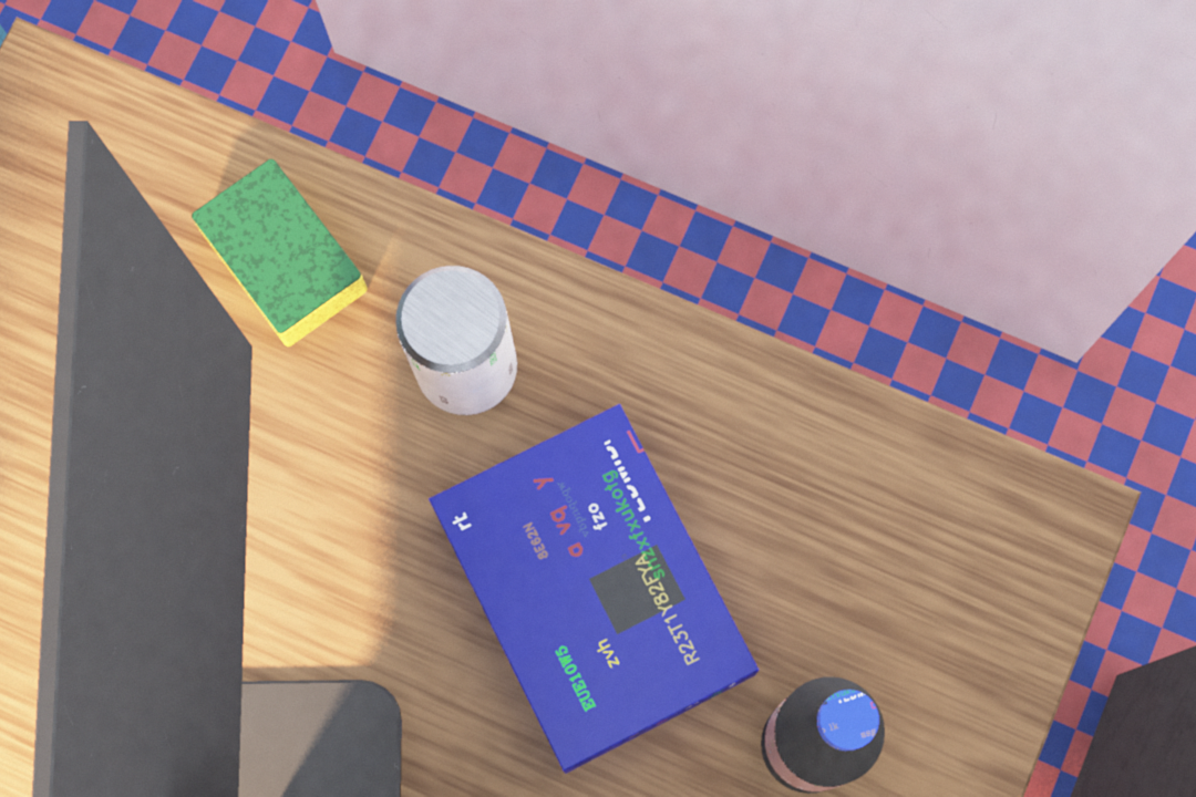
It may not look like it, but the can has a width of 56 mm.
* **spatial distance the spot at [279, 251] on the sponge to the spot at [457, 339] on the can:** 152 mm
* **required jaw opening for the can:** 56 mm
